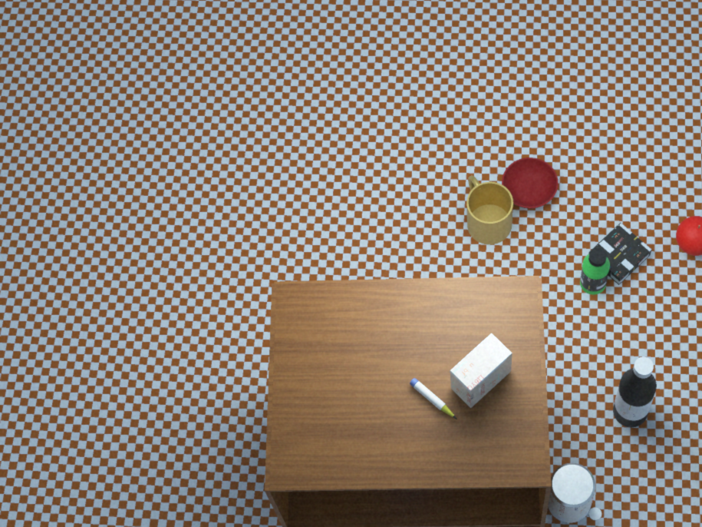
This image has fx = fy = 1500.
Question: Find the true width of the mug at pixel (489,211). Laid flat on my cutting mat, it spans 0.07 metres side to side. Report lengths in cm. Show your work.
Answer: Physical size ≈ 7.0 cm (your figure)
There's nothing to calculate: the width is 7.0 cm.
